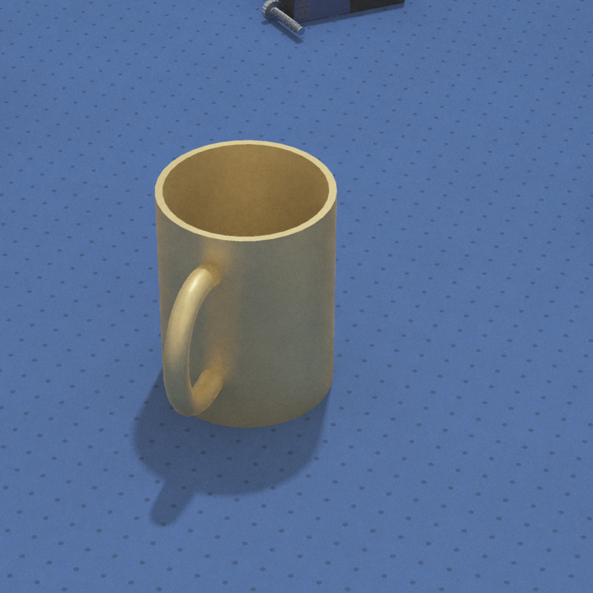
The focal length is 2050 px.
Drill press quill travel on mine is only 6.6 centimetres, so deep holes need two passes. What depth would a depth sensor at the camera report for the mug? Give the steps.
Physical size ≈ 11.7 cm
Opposite edges: (245, 140), (245, 427)
Size in the image = 427 - 140 = 287 px
Depth = focal length · physical size / size in the image = 2050 · 11.7 / 287 = 83.6 cm
